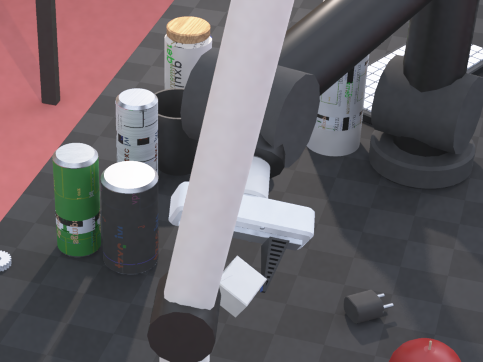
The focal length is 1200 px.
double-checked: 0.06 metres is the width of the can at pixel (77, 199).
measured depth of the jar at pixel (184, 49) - 1.97 metres.
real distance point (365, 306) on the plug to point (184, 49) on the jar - 0.61 metres.
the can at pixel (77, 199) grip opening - 0.06 metres.
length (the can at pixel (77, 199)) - 0.16 metres.
